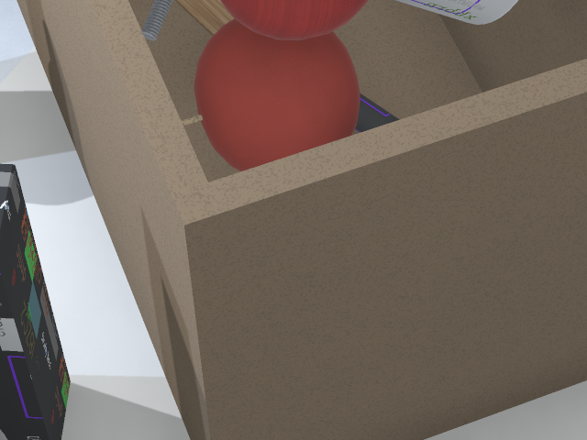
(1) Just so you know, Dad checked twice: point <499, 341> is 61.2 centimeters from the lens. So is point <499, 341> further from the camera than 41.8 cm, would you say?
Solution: Yes
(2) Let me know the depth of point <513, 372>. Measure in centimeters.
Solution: Approx. 63.6 cm
